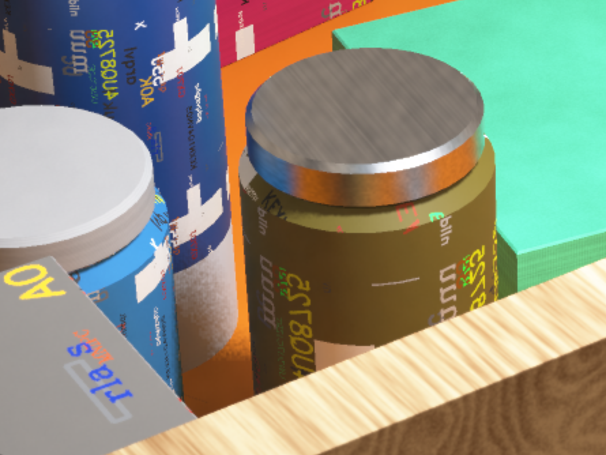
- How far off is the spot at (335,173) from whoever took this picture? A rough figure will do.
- 90cm
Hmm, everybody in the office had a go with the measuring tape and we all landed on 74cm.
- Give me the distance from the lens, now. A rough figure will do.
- 74cm
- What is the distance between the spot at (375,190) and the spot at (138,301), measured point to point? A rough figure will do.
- 7cm
